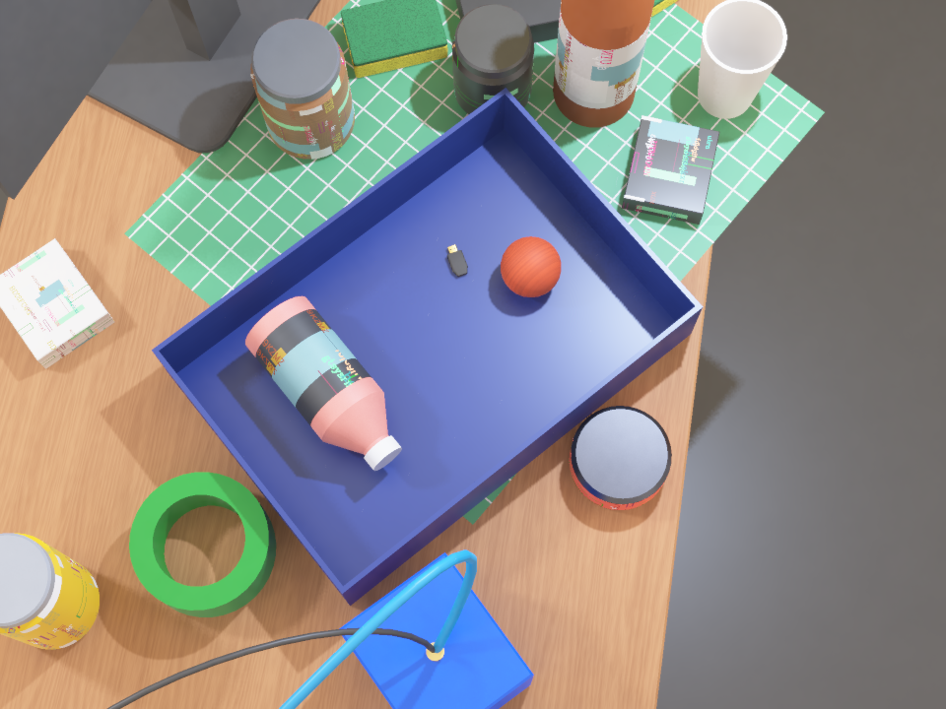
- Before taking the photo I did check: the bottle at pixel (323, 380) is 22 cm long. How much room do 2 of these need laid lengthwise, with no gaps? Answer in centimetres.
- That would be 44 cm.
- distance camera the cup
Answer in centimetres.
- Depth: 188 cm.
